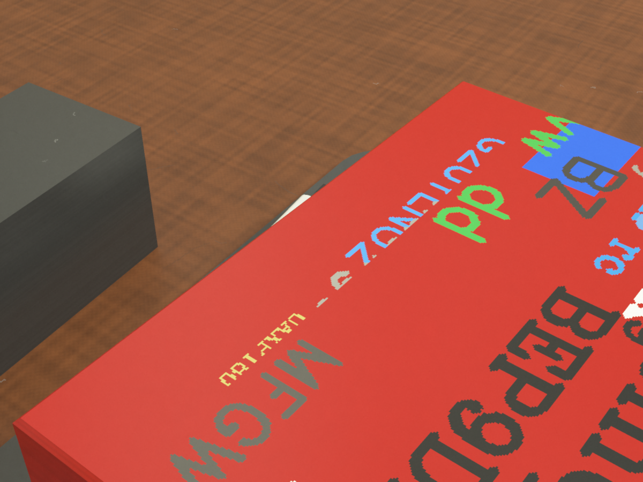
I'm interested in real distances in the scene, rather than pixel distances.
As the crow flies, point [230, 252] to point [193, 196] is 3 cm.
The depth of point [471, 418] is 11 cm.
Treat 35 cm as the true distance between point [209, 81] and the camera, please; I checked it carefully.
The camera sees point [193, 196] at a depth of 30 cm.
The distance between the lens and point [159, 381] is 12 cm.
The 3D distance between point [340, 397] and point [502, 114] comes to 7 cm.
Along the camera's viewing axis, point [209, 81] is 35 cm out.
